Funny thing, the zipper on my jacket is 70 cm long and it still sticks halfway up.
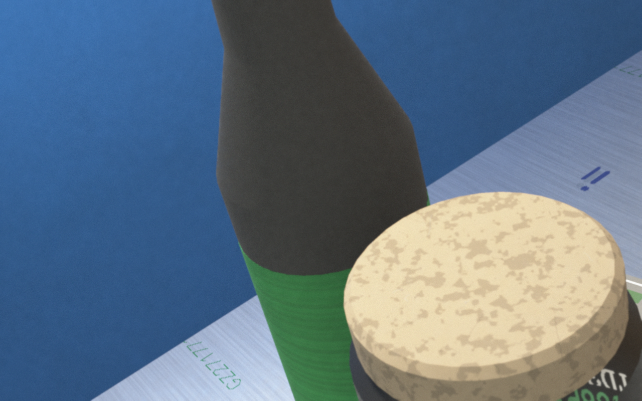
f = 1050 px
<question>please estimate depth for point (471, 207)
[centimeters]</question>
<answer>25.4 cm</answer>
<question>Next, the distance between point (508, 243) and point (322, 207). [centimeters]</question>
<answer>6.4 cm</answer>
